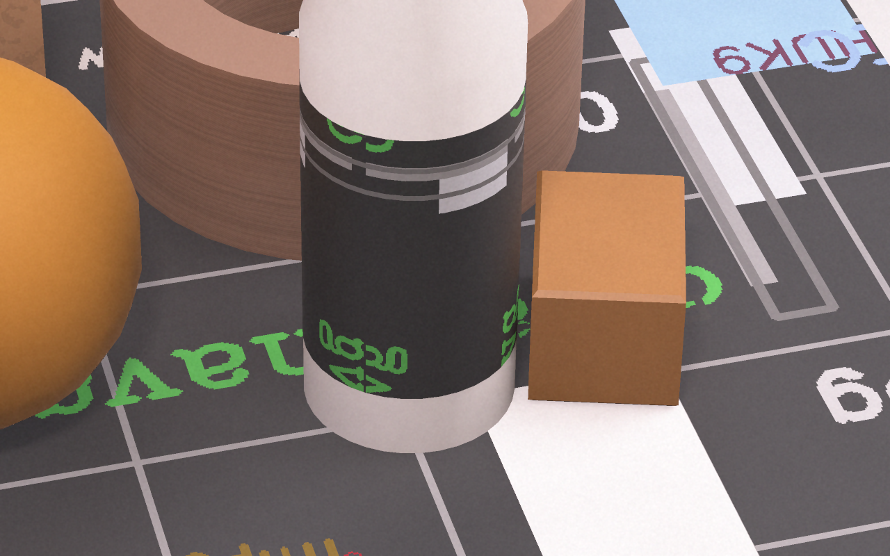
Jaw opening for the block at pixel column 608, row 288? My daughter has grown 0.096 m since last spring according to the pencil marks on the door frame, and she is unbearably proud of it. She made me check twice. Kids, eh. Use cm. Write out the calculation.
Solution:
Depth ≈ 72.0 cm
Edge pixels: (533, 285), (685, 291)
Apparent span = √((685 - 533)² + (291 - 285)²) = 152 px
Focal length ≈ 3470 px
True span = depth × apparent span / focal length = 72.0 × 152 / 3470 = 3.2 cm
